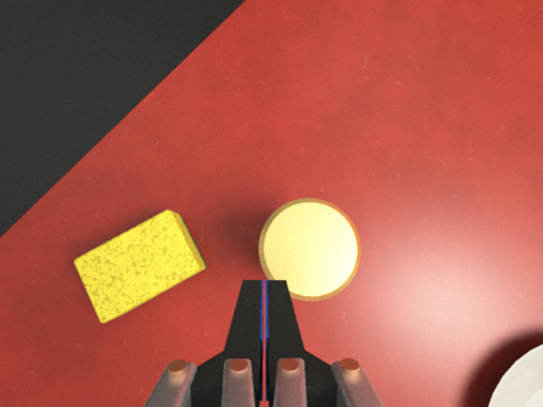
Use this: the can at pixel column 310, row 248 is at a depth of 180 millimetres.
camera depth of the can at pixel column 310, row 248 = 180 millimetres
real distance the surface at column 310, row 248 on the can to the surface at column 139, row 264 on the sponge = 140 millimetres
